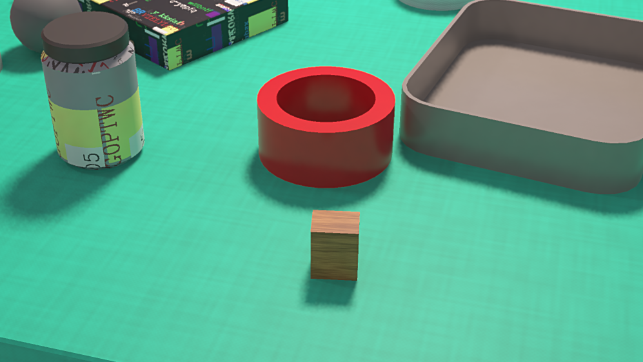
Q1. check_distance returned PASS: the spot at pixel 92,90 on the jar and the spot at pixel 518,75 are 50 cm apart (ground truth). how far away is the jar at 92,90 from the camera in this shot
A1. ~87.3 cm.

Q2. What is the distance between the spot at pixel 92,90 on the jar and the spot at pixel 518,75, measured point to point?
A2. 50 cm.

